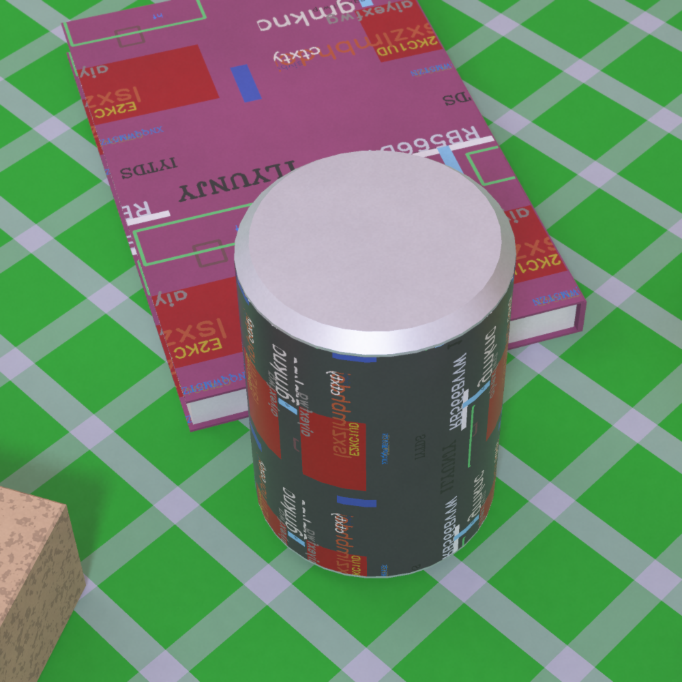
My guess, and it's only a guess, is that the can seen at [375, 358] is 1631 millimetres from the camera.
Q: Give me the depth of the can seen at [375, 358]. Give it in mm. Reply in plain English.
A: The depth of the can seen at [375, 358] is 412 millimeters.
